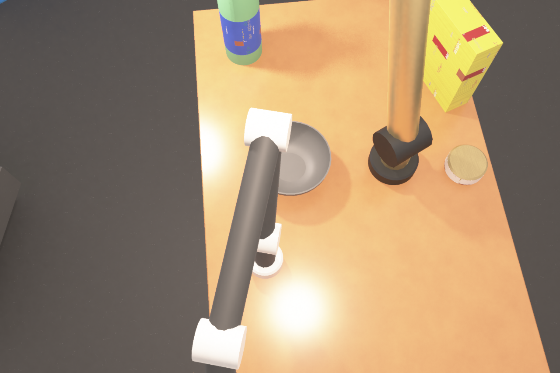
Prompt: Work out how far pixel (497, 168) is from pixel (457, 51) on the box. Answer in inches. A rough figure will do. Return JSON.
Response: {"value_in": 49}

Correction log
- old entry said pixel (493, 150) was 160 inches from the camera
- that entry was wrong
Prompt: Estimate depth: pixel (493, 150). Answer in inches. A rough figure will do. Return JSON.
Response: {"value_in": 88}

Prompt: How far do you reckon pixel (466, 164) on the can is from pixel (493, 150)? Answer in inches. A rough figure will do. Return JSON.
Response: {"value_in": 47}

